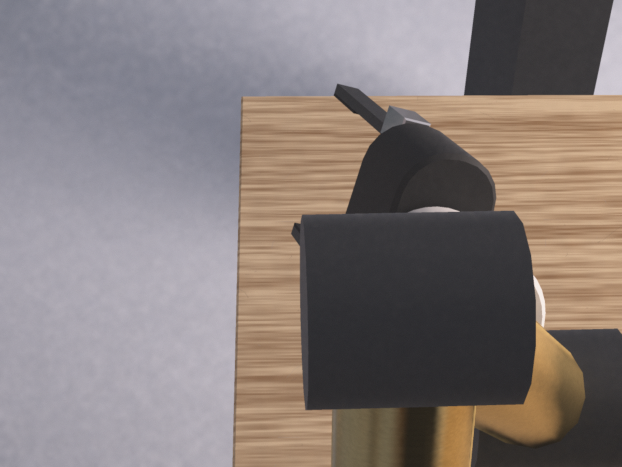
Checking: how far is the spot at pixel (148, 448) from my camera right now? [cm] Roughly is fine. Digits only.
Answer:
177
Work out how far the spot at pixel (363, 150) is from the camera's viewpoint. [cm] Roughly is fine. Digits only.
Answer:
115
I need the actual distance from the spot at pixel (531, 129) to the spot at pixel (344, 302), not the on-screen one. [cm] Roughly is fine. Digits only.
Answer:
87
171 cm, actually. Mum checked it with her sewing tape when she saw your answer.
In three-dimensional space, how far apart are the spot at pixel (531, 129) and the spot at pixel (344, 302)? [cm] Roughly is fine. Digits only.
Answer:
171
